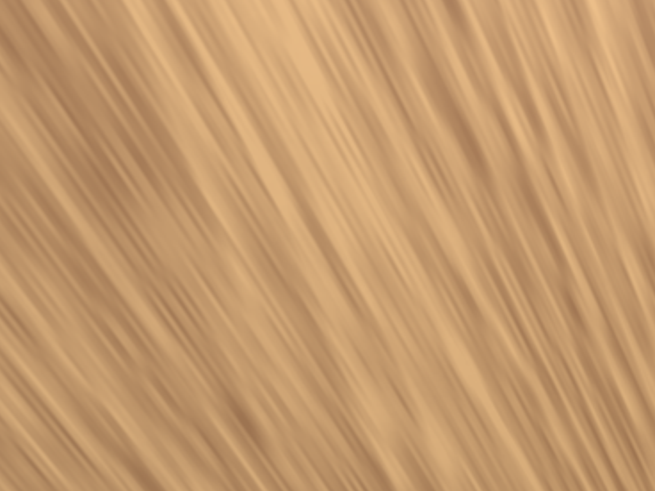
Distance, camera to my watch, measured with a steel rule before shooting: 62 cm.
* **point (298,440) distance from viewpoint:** 12 cm.
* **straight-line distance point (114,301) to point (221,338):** 1 cm.
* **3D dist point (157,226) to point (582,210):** 4 cm.
